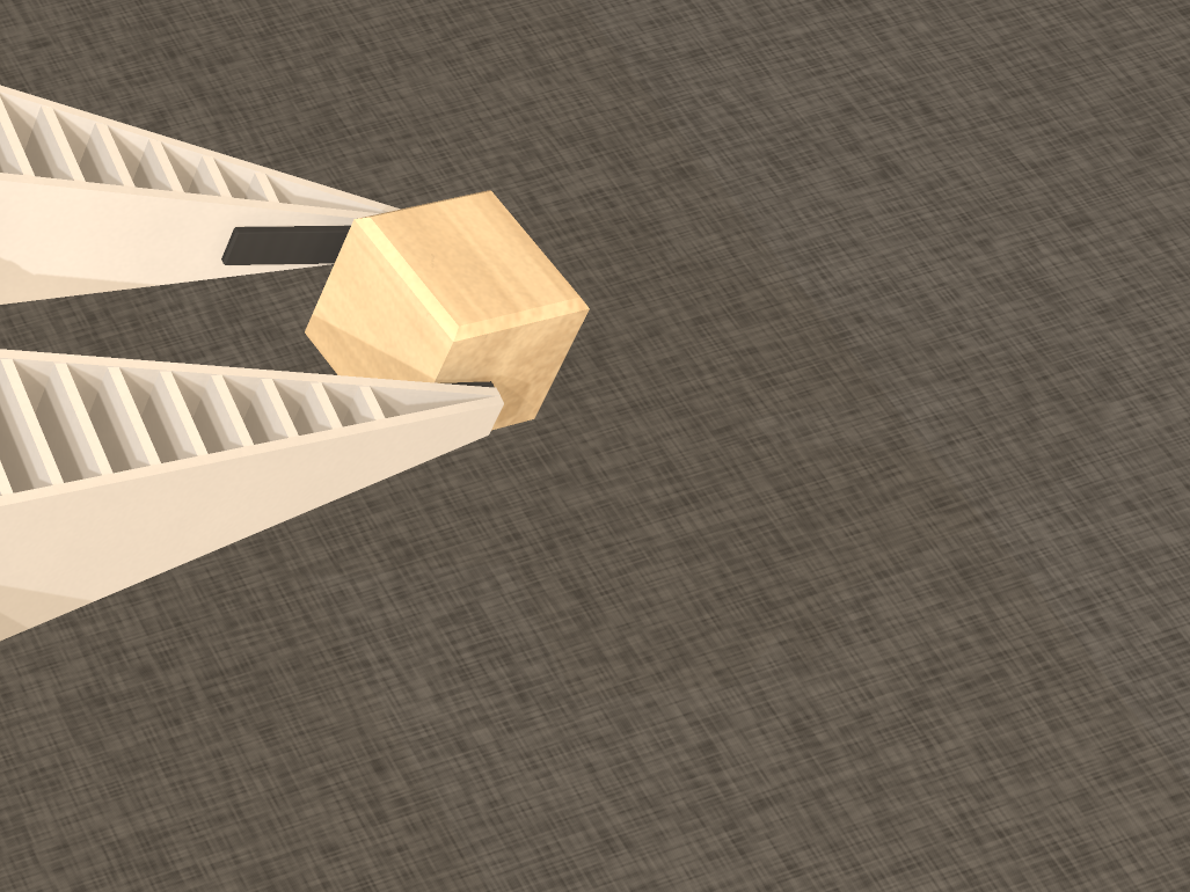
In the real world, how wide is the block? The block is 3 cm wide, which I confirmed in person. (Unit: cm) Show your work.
Real size ≈ 3.0 cm (as stated)
Answer: 3.0 cm
